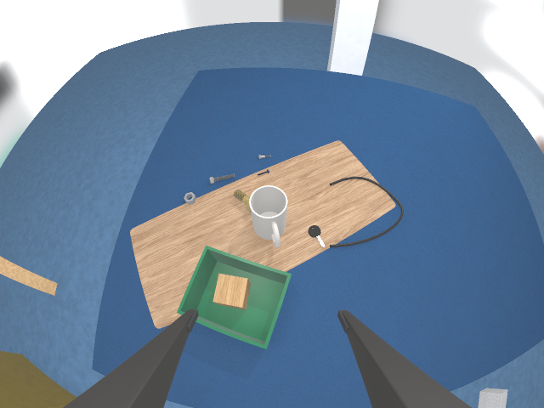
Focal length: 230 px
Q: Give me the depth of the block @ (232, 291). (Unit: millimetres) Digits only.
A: 379
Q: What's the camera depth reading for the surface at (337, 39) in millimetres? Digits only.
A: 1714
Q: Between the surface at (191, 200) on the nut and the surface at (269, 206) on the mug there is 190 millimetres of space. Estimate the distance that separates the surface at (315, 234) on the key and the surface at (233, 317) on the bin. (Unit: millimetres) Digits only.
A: 248
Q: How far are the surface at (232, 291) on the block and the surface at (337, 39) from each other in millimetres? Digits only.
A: 2289
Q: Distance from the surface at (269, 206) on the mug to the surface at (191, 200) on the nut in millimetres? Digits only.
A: 190
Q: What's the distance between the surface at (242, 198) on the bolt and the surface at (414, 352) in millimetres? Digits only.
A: 522
